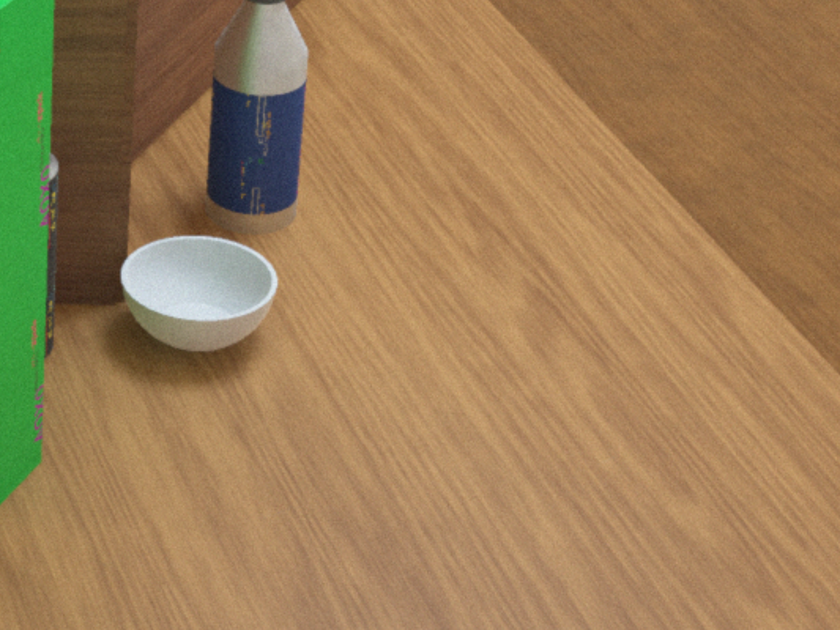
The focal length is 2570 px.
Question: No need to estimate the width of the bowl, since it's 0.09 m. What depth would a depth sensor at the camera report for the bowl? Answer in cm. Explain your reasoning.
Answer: Real size = 9.0 cm (as stated)
Edges: (125, 293), (275, 293)
Apparent size = 275 - 125 = 150 px
Depth = focal length * real size / apparent size = 2570 * 9.0 / 150 = 154.2 cm
